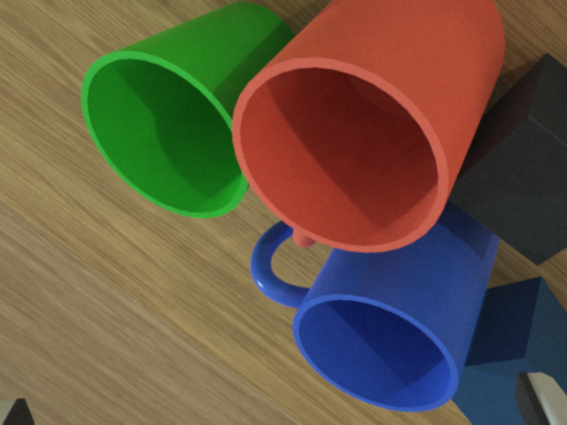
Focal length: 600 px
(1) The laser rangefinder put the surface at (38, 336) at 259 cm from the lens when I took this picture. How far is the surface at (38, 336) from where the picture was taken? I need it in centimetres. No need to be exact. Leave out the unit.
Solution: 259
